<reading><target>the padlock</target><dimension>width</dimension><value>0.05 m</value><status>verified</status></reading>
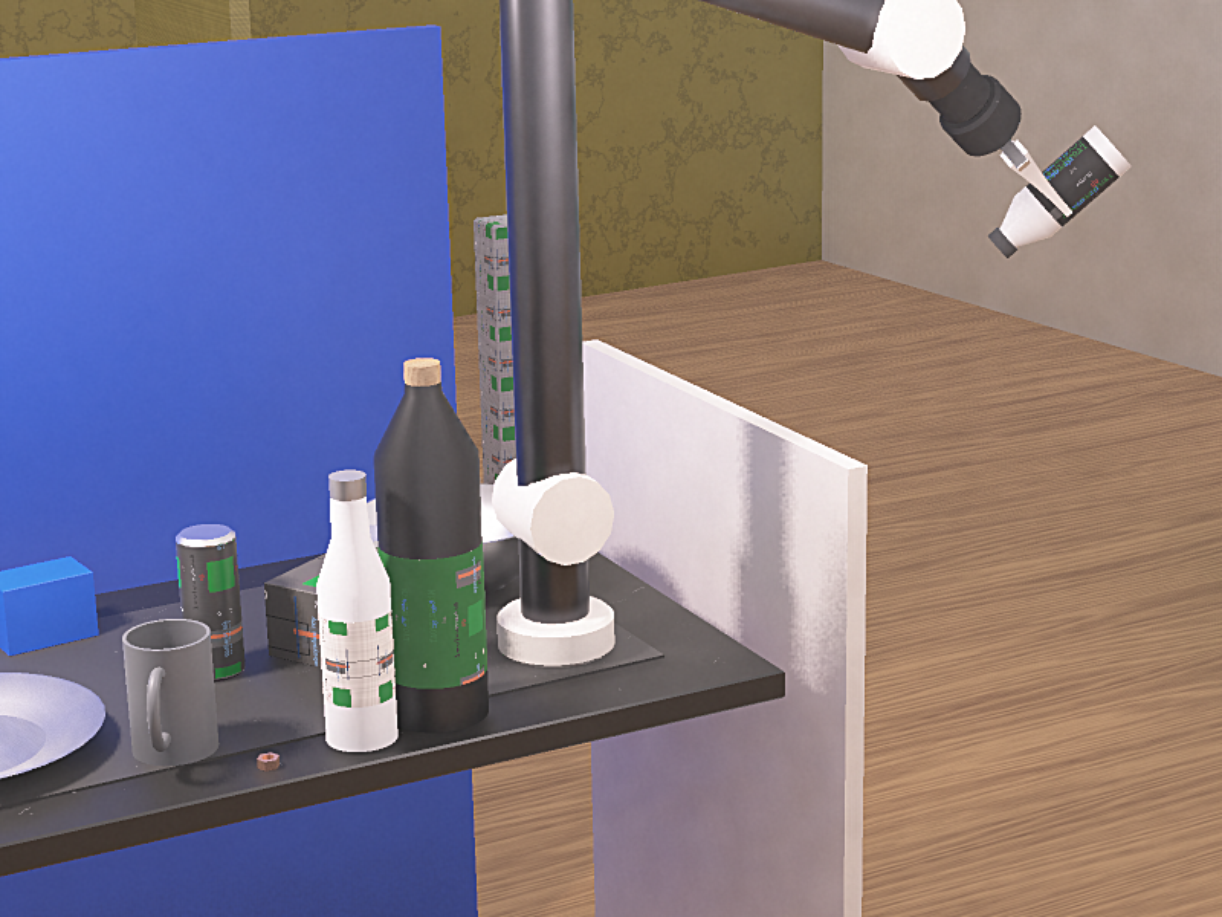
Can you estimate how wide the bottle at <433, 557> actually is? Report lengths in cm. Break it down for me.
Depth: about 191.7 cm
Opposite edges: (378, 547), (482, 542)
Apparent span = sqrt((482 - 378)^2 + (547 - 542)^2) = 104 px
Focal length: about 2300 px
Physical span = depth * apparent span / focal length = 191.7 * 104 / 2300 = 8.7 cm
